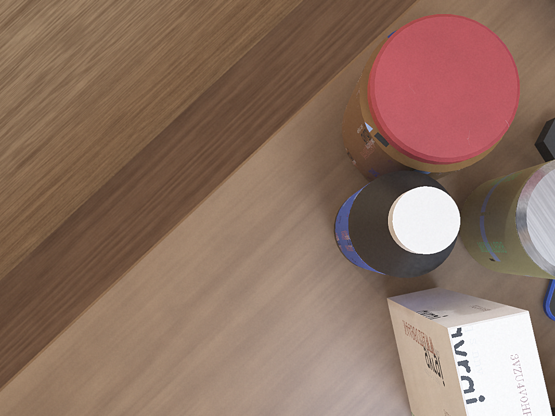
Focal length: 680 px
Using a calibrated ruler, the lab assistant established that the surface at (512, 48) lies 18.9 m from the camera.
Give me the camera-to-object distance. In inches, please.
Roughly 18.9 inches. The 18.9 m figure must have the wrong number or unit.
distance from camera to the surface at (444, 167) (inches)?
roughly 14.2 inches
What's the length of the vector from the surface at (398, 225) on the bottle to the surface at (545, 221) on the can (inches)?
roughly 3.8 inches
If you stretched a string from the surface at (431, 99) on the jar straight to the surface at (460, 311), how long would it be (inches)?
roughly 4.2 inches
